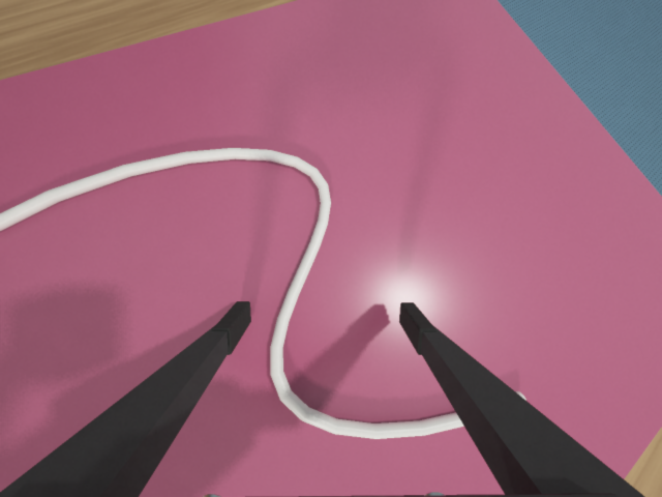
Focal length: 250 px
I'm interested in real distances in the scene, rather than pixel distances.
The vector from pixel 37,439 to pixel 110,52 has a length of 21.4 cm.
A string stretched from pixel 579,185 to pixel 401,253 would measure 16.5 cm.
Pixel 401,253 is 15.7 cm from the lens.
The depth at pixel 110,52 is 15.7 cm.
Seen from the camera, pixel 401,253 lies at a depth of 15.7 cm.
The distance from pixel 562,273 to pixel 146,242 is 26.6 cm.
